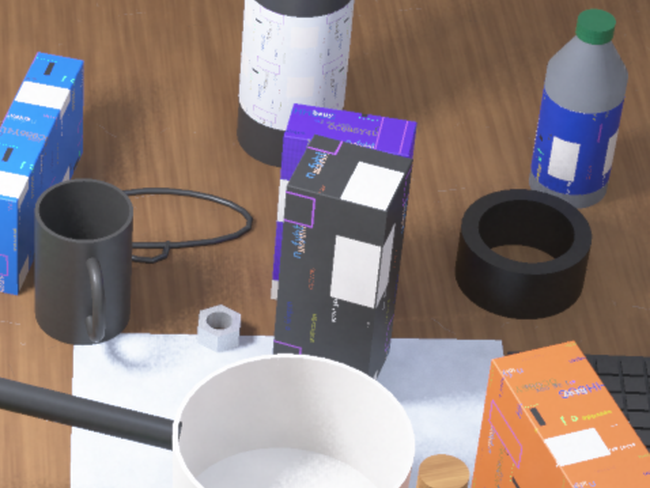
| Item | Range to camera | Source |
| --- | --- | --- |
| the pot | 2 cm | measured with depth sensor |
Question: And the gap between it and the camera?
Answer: That 2 cm doesn't fit this picture. I'd estimate 2.01 m.

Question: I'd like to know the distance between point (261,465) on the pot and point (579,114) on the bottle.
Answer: Roughly 0.41 m.

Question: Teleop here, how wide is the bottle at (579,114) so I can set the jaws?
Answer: Approximately 0.06 m.

